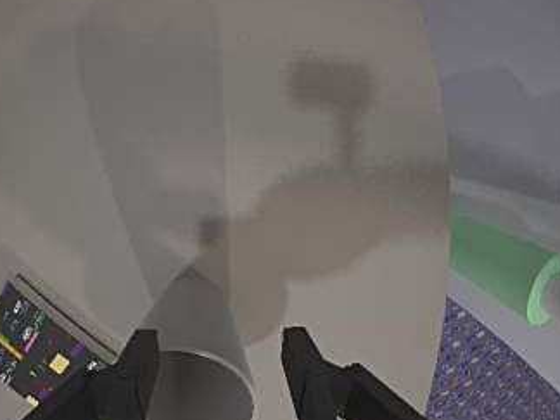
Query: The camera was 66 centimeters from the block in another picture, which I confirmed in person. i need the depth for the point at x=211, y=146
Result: approx. 22 centimeters
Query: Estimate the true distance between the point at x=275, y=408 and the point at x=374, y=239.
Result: approx. 18.7 centimeters
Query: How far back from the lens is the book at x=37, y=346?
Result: approx. 20.4 centimeters
